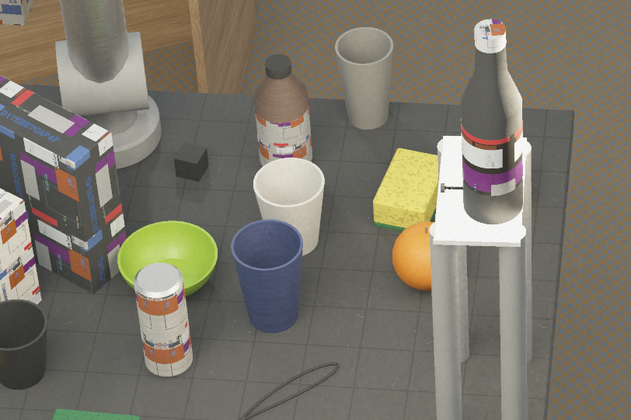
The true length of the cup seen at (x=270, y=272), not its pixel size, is 0.13 meters.
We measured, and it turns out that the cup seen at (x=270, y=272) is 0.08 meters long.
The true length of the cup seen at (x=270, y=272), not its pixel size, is 0.08 meters.
